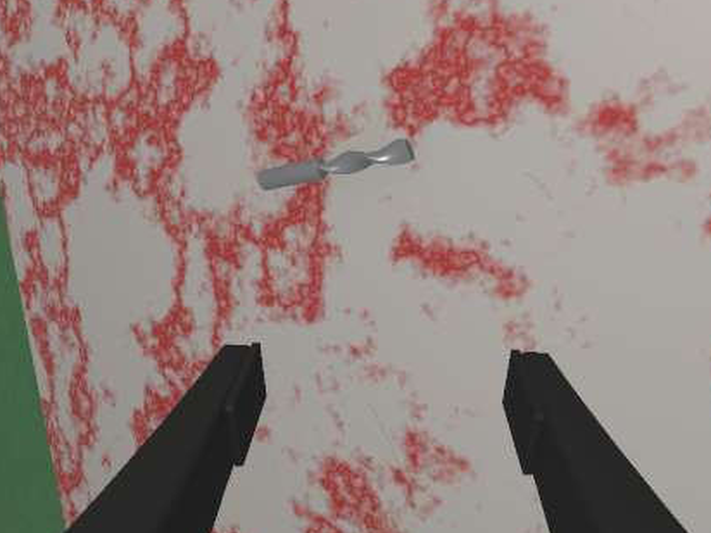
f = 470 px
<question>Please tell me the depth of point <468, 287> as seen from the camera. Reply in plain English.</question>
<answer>Approximately 23.8 cm.</answer>
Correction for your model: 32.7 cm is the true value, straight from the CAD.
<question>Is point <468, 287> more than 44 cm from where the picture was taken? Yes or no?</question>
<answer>no</answer>
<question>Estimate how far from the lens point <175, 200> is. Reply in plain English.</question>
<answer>That's 48.4 cm.</answer>
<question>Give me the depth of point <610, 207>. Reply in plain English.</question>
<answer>The depth is 27 cm.</answer>
